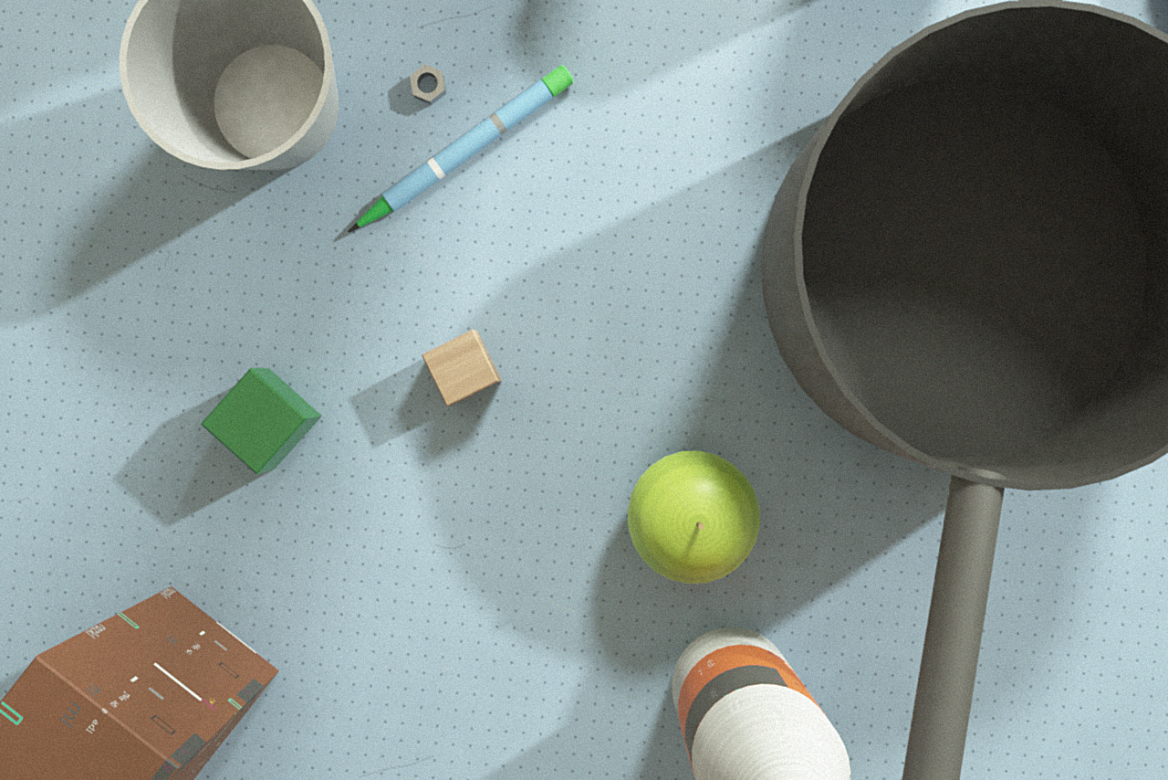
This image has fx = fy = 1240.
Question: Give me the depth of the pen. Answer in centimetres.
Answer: ~60.9 centimeters

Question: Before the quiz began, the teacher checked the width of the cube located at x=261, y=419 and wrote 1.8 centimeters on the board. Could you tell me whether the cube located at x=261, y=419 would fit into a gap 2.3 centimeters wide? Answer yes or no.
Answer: yes

